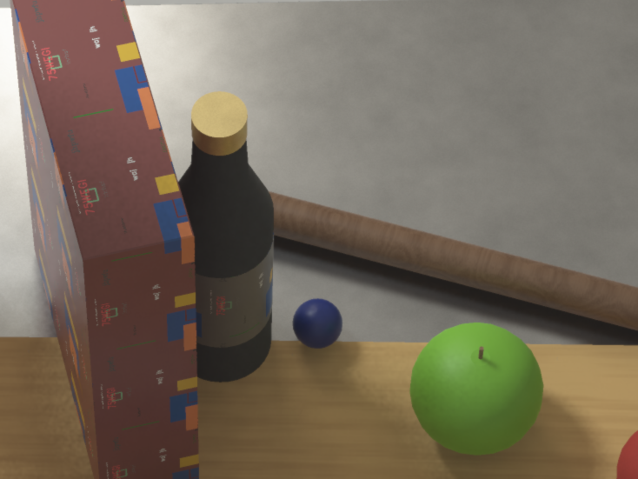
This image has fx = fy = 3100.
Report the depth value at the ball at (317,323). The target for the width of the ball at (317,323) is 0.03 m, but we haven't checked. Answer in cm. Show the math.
Physical span ≈ 2.9 cm
Edge pixels: (293, 323), (342, 323)
Span in pixels = 342 − 293 = 49 px
Depth = focal length × physical span ÷ span in pixels = 3100 × 2.9 ÷ 49 = 183.5 cm
